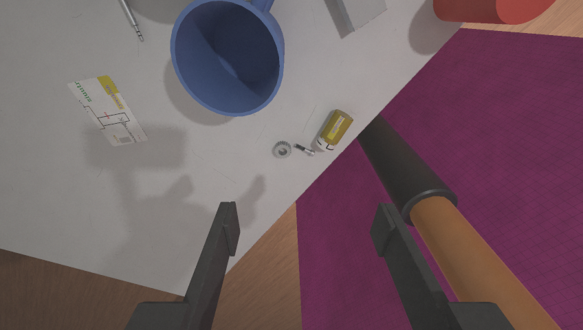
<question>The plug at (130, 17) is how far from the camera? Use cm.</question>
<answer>21.7</answer>
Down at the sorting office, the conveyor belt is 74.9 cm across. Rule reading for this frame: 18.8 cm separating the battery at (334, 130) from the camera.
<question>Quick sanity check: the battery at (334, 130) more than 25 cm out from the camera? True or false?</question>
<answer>False</answer>
